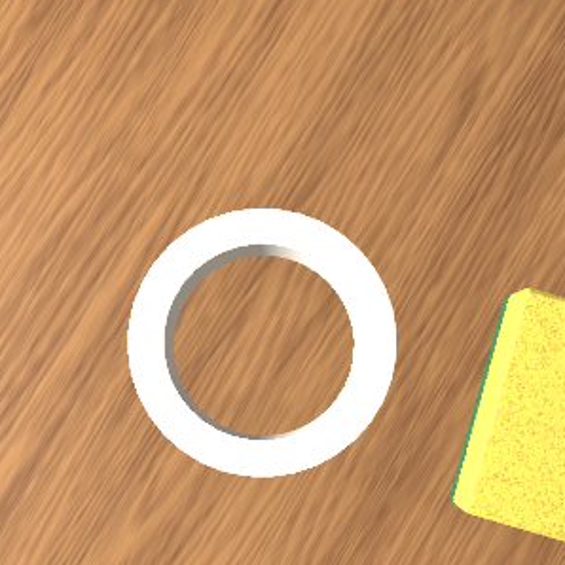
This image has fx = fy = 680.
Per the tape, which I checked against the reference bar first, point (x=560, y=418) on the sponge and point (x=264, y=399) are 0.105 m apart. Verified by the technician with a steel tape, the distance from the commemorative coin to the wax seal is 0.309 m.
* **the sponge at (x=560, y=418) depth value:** 0.232 m.
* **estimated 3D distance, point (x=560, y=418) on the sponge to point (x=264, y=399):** 0.105 m.
